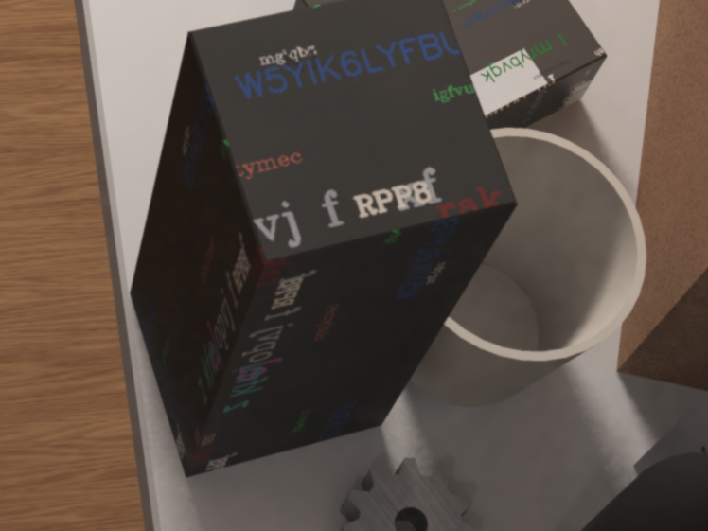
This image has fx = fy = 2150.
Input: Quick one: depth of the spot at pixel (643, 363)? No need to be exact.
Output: about 76 centimeters
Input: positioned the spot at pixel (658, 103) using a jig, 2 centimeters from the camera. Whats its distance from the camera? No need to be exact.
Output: 2 centimeters can't be right. It looks like about 80 centimeters.
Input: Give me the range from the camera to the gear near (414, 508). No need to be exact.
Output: about 72 centimeters
